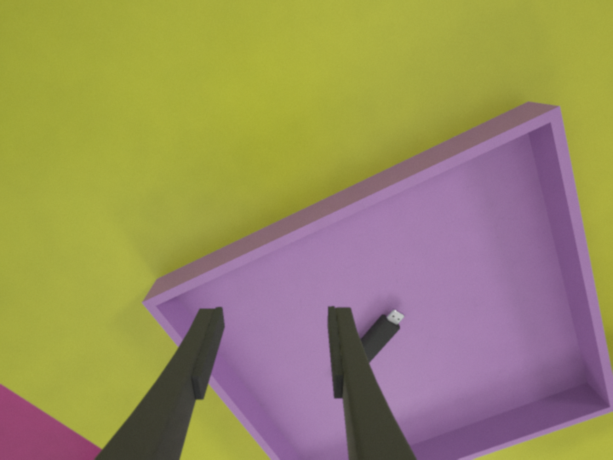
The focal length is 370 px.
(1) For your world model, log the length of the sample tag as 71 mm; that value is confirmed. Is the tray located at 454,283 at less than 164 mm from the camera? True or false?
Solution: False
